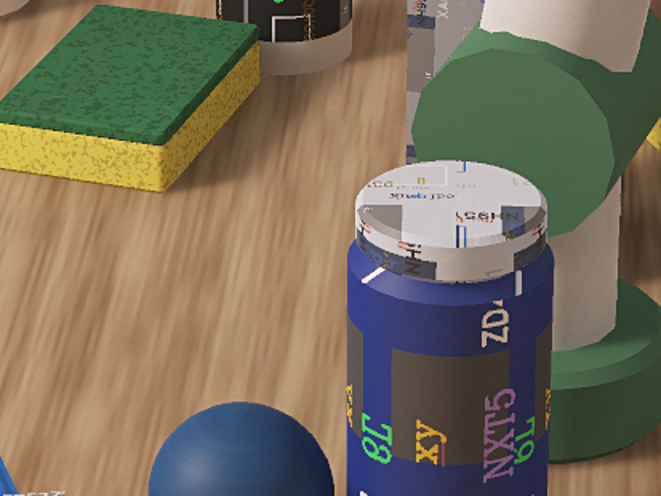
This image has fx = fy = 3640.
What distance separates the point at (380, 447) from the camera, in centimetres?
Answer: I'd estimate 112.6 cm.
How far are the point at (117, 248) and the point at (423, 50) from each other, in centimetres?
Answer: Around 14.7 cm.
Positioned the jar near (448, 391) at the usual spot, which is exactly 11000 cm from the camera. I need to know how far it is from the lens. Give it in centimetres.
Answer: It looks closer to 110.7 cm, so I'd double-check that 11000 cm.
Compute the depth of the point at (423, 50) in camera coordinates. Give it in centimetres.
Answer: Looks like 132.7 cm.
